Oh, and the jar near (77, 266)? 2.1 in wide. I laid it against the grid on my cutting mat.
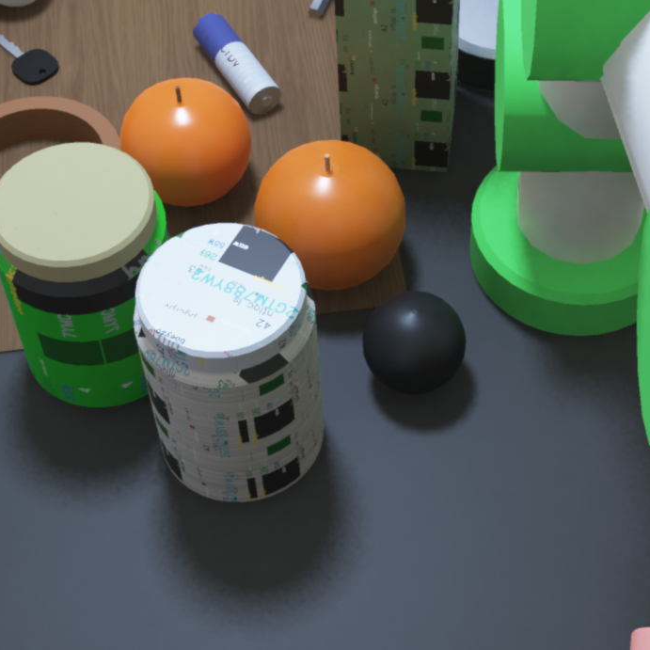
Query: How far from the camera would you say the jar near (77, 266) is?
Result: 21 in
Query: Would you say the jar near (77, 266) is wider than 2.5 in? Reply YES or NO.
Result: NO
